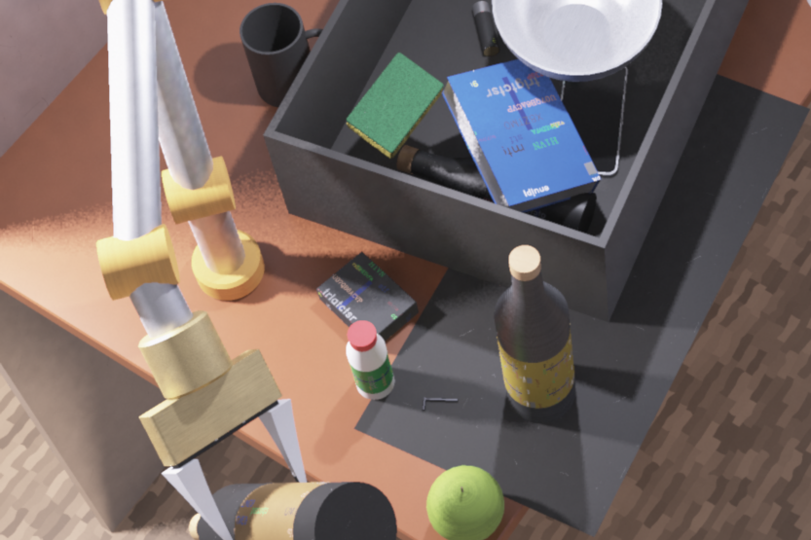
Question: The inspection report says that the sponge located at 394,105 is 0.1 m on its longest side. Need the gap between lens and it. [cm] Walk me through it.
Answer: Real size ≈ 10.0 cm (from the question)
Endpoints: (367, 141), (422, 69)
Size in pixels = √((422 − 367)² + (141 − 69)²) = 91 px
Focal length ≈ 1960 px
Distance from the camera = focal length × real size ÷ size in pixels = 1960 × 10.0 ÷ 91 = 215.4 cm
